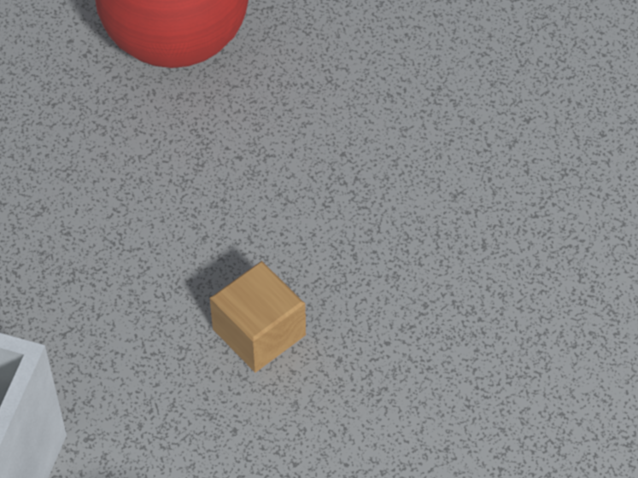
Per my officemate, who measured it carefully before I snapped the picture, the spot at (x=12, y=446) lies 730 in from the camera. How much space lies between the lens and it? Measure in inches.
It looks closer to 30.1 in, so I'd double-check that 730 in.
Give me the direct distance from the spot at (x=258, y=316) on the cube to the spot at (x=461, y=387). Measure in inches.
3.7 in
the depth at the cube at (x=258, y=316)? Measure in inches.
32.8 in
